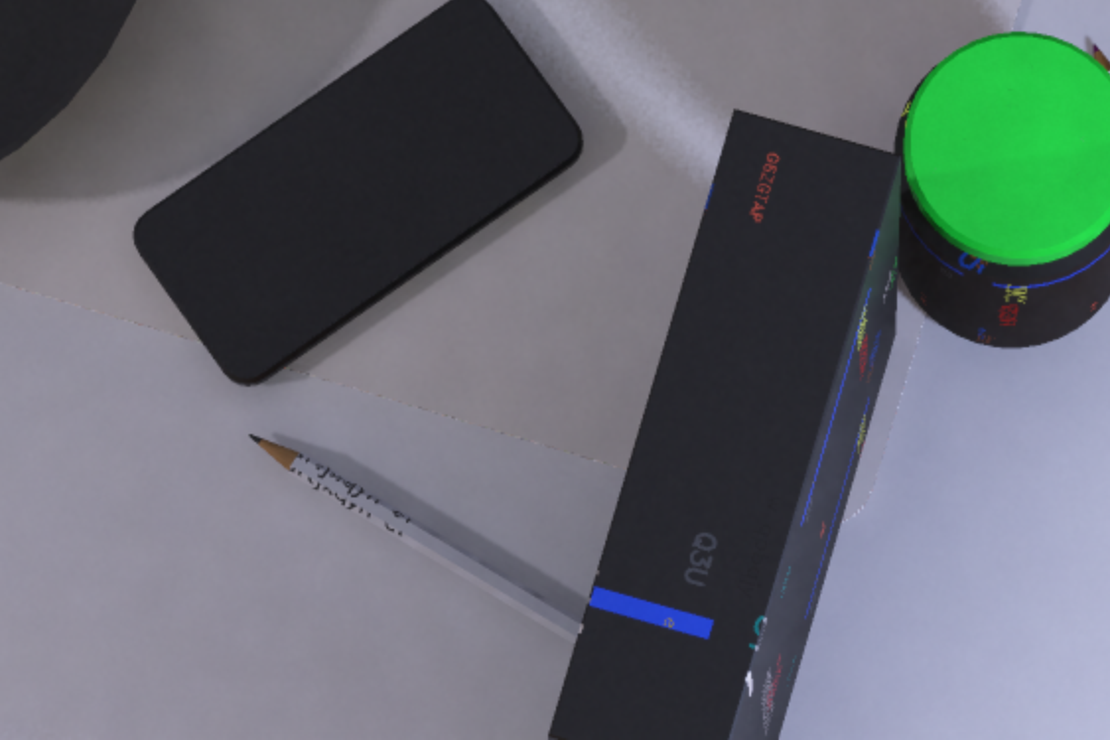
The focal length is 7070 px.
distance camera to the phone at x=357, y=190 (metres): 2.4
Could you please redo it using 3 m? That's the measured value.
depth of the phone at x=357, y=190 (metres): 3
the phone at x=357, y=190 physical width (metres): 0.1
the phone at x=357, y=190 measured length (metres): 0.2
